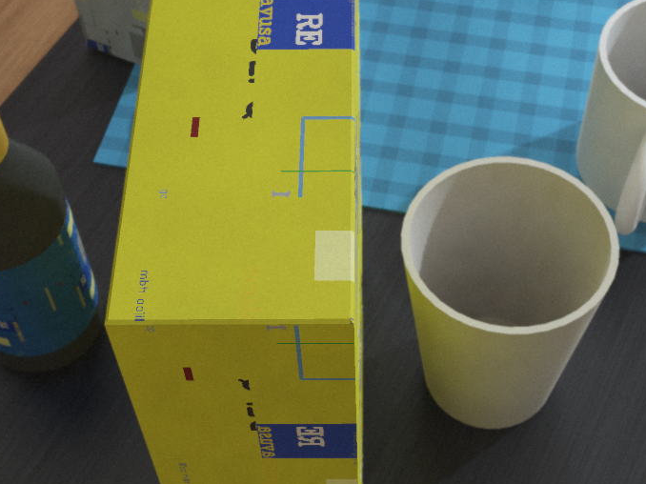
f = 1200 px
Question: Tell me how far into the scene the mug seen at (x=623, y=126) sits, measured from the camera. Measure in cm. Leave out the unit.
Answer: 56.2

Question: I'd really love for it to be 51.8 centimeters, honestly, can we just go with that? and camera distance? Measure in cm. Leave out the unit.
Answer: 56.2

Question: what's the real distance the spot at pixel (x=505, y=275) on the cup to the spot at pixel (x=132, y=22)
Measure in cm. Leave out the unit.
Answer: 25

